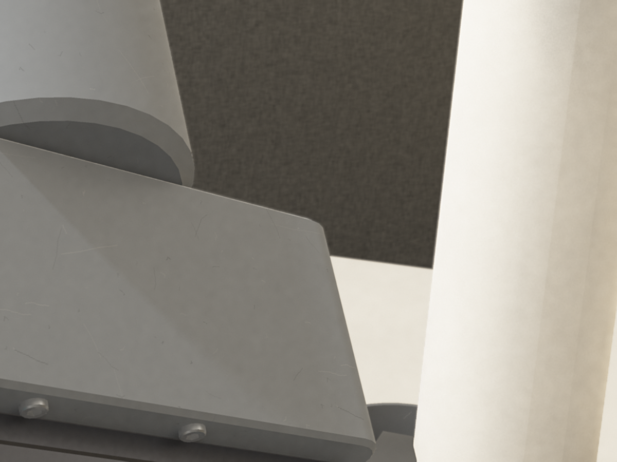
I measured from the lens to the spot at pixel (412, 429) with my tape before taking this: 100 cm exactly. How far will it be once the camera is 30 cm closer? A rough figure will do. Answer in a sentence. It works out to 70 cm.
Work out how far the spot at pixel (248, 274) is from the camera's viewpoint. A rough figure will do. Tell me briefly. 35 cm.
